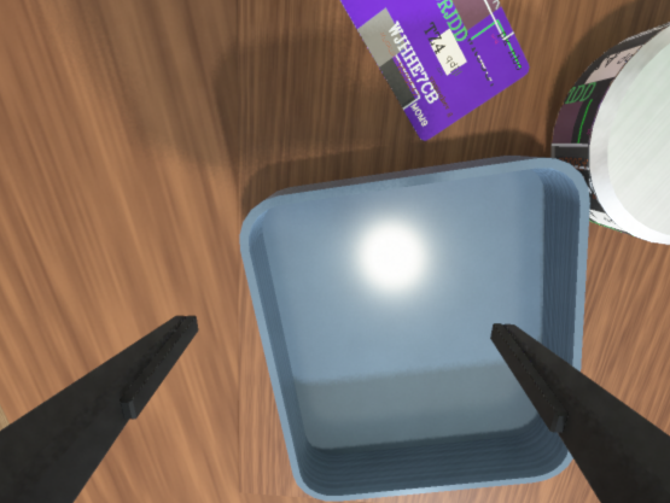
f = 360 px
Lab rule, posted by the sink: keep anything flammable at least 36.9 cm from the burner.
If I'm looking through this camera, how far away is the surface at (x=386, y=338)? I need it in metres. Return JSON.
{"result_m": 0.192}
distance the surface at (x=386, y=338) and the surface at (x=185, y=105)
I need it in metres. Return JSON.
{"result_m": 0.151}
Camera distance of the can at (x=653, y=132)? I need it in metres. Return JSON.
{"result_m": 0.129}
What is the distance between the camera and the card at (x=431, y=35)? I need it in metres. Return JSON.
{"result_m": 0.152}
